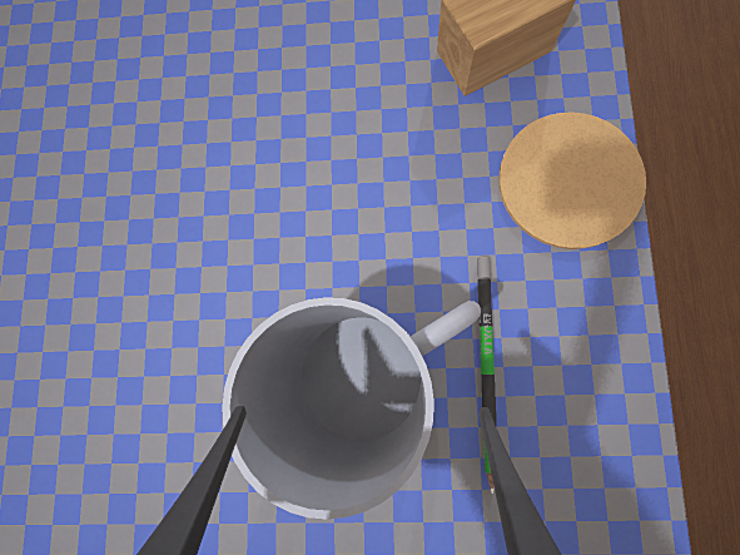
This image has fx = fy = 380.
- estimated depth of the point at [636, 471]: 21.5 cm.
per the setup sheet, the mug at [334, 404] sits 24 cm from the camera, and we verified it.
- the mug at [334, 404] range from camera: 24 cm.
